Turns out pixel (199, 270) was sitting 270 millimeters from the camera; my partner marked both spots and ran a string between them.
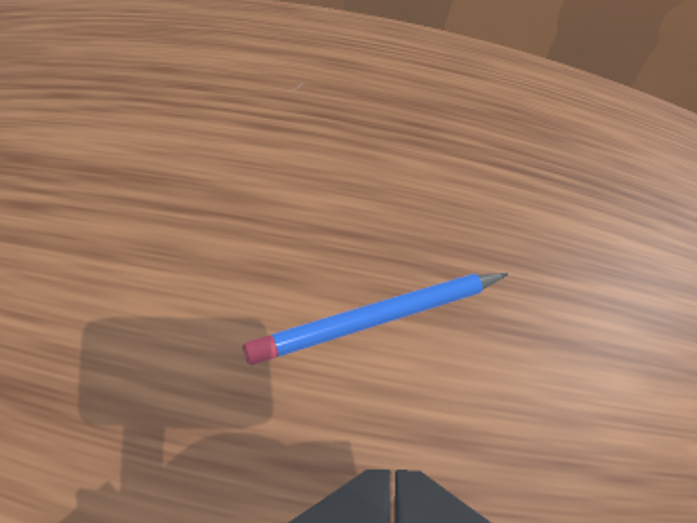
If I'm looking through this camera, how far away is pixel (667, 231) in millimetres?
around 328 millimetres
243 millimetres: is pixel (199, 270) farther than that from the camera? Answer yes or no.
yes
